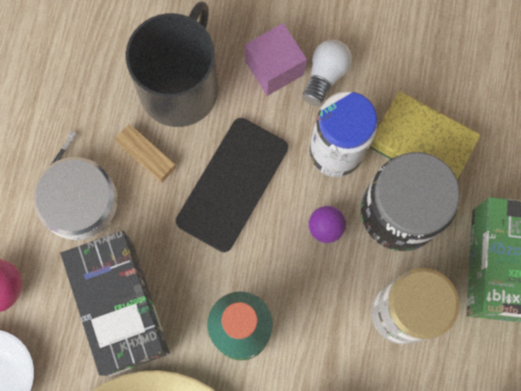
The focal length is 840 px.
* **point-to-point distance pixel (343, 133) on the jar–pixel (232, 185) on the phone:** 16.1 centimeters
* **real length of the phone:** 14.2 centimeters
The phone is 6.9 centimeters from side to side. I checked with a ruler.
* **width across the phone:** 6.9 centimeters
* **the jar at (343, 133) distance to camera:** 81 centimeters
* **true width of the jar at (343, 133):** 5.8 centimeters
